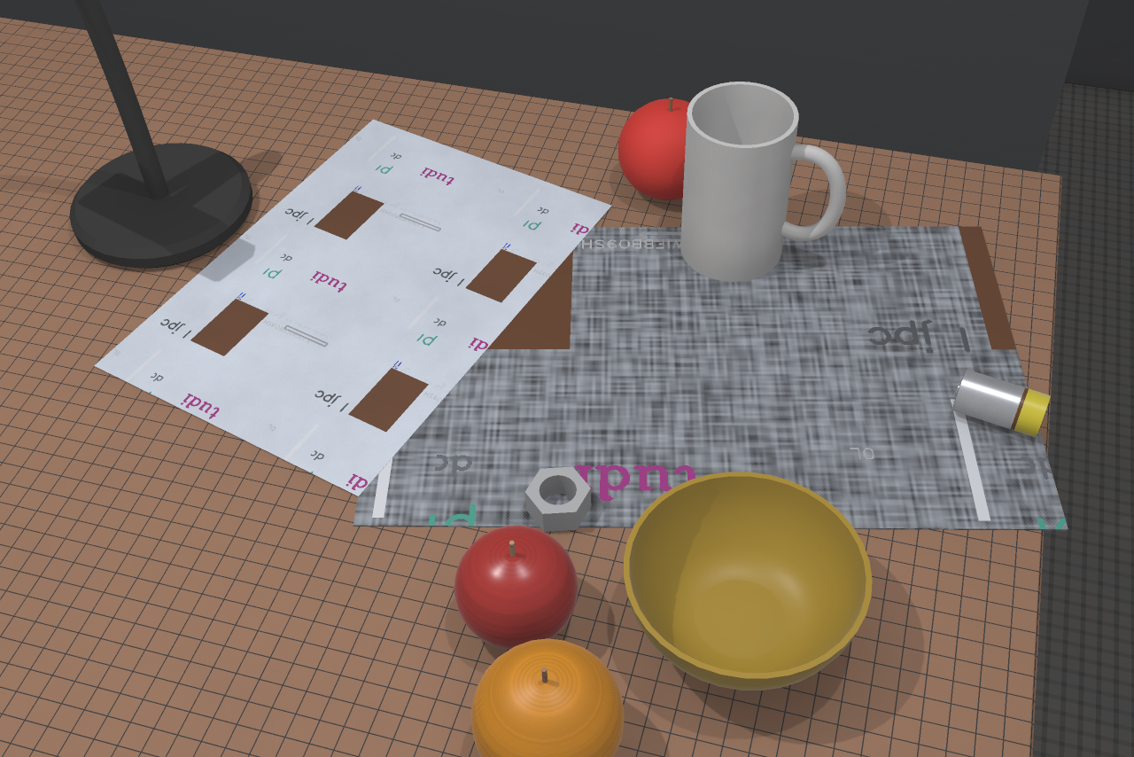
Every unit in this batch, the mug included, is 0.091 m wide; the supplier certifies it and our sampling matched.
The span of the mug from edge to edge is 0.091 m.
